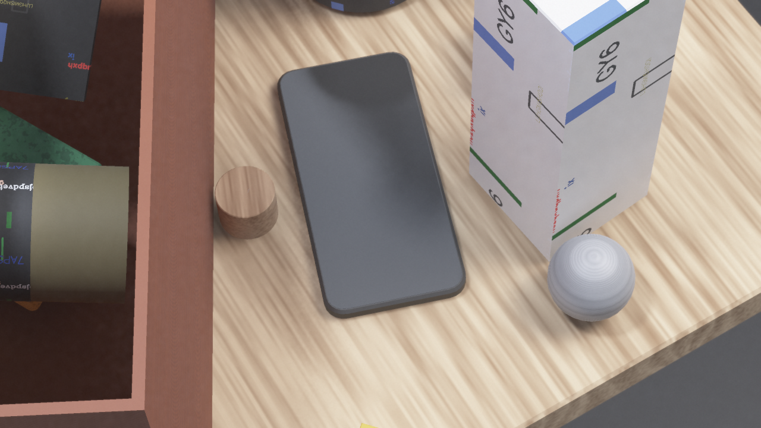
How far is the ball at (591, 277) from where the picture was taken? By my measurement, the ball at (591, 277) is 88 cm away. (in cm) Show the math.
Distance = 88.0 cm (given)
There's nothing to calculate: the depth is 88.0 cm.
